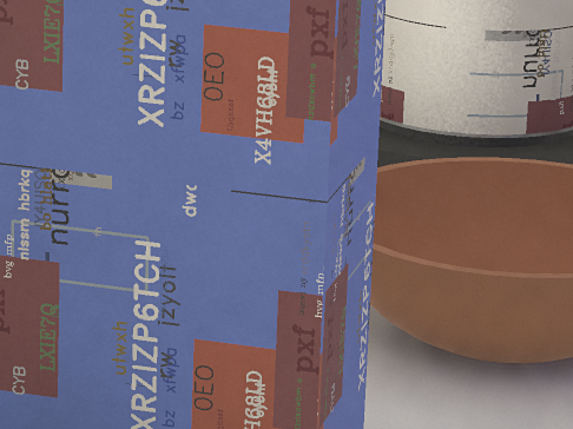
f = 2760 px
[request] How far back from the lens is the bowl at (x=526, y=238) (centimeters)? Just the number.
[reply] 68.9
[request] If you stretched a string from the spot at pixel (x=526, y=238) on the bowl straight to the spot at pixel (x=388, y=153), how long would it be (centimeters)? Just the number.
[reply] 10
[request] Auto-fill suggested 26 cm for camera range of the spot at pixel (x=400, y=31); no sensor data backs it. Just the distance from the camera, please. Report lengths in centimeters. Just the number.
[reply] 78.4
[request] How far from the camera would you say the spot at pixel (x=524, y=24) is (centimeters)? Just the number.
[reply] 77.5
